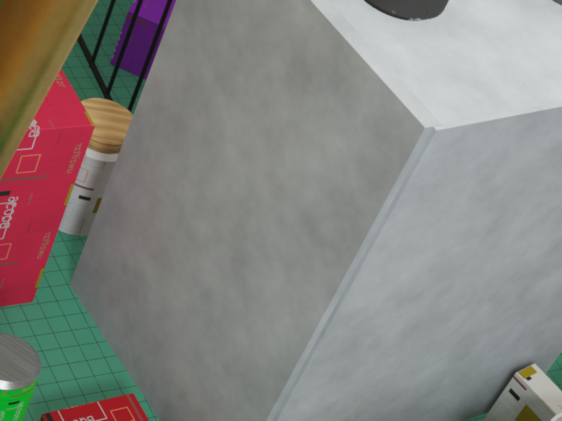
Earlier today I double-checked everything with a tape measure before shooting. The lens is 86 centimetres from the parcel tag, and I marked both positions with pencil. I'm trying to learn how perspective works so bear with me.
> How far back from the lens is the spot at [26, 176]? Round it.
115 centimetres
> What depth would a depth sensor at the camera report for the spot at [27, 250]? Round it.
122 centimetres
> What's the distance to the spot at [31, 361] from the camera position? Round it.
105 centimetres
